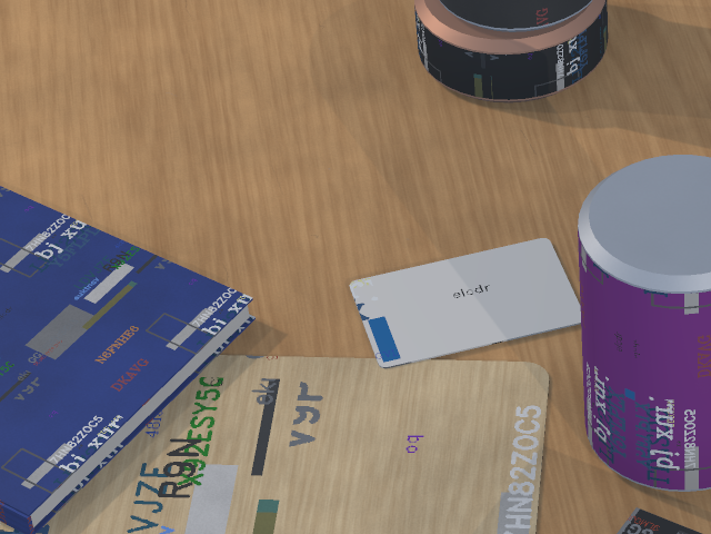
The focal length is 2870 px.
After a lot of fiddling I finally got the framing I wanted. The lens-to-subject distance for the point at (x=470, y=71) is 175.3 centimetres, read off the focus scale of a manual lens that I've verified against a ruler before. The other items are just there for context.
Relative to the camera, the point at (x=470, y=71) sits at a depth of 175.3 centimetres.
